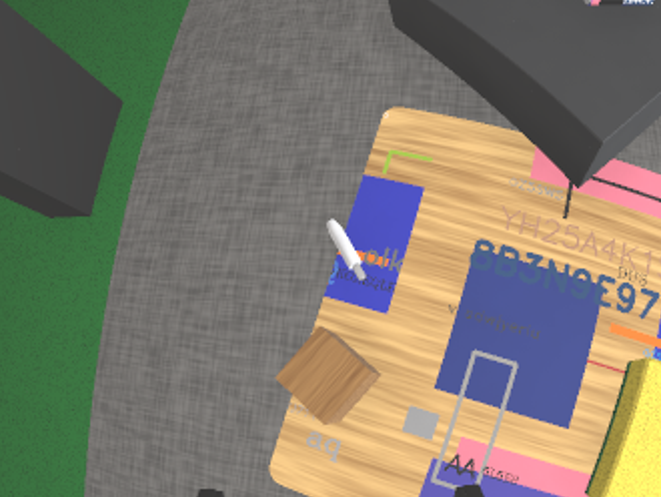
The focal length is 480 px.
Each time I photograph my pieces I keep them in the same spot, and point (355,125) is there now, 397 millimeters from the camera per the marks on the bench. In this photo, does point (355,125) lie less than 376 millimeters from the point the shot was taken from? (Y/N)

N

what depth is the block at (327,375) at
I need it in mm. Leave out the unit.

296

